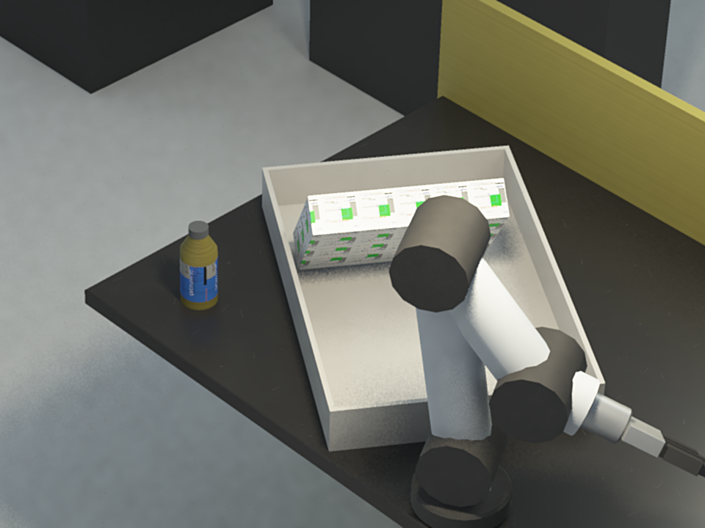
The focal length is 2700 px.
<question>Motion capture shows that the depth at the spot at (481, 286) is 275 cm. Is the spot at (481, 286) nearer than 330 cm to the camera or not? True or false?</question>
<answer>True</answer>
